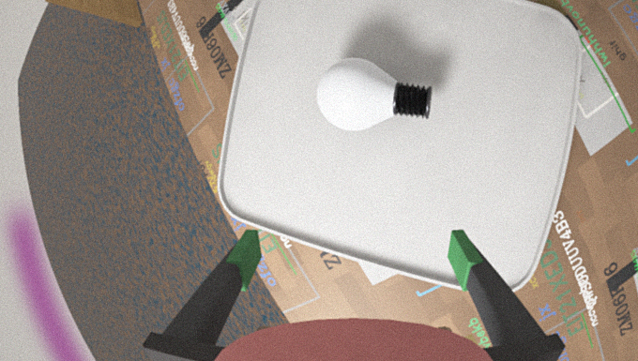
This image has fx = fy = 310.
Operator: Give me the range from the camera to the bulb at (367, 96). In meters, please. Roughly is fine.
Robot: 0.21 m
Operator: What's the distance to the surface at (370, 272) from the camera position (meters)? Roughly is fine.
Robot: 0.27 m
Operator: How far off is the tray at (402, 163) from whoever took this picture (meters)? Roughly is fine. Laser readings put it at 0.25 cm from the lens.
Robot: It looks closer to 0.25 m, so I'd double-check that 0.25 cm.
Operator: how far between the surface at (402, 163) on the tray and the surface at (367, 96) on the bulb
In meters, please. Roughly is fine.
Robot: 0.07 m
